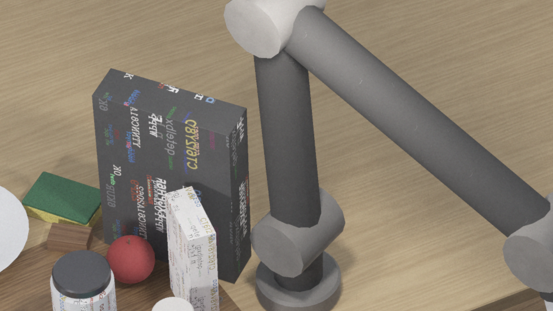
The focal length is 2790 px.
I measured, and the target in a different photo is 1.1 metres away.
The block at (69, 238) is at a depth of 3.9 metres.
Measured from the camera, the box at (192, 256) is 3.7 metres away.
